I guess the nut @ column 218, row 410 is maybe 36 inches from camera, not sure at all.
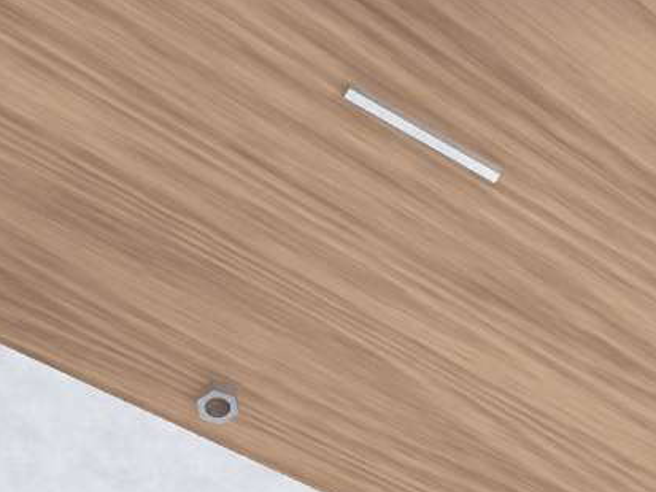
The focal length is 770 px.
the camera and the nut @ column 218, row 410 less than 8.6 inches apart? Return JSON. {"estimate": false}
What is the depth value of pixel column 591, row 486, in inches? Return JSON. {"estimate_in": 11.6}
